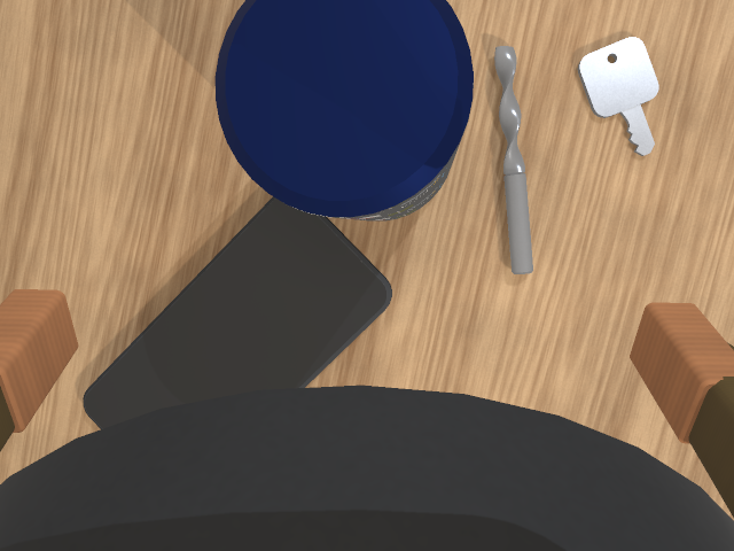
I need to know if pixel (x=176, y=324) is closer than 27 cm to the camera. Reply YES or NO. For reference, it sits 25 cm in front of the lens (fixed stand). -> YES.
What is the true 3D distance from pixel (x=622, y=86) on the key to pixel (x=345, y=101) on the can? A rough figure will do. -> About 14 cm.
